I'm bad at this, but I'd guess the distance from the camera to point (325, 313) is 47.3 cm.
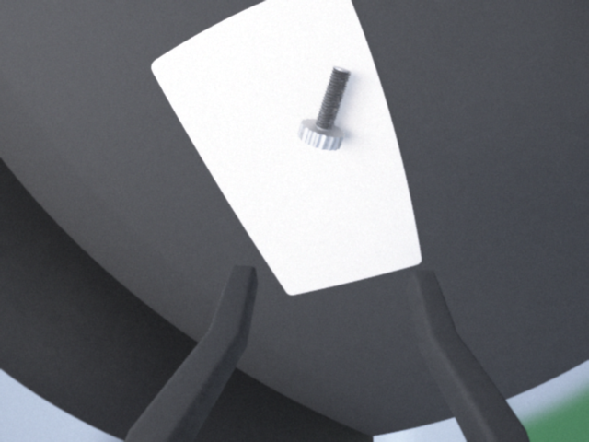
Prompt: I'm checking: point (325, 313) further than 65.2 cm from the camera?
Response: Nope.

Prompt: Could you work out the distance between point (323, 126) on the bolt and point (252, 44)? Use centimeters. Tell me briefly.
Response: That's roughly 11.4 cm.

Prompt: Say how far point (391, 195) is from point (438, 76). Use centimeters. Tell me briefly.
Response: About 16 cm.

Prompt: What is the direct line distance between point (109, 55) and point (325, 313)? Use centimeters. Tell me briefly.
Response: Just about 52.6 cm.

